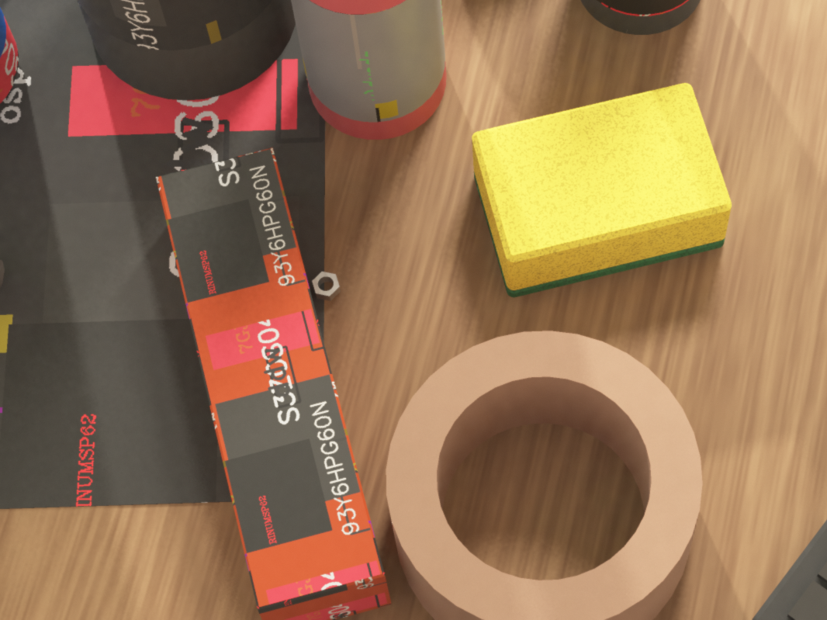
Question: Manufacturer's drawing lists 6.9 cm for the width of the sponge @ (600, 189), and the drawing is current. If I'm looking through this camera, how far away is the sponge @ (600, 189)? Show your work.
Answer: Real size = 6.9 cm (as stated)
Opposite edges: (485, 217), (716, 161)
Size in the image = √((716 - 485)² + (217 - 161)²) = 238 px
Focal length ≈ 2070 px
Depth = focal length × real size / size in the image = 2070 × 6.9 / 238 = 60.0 cm
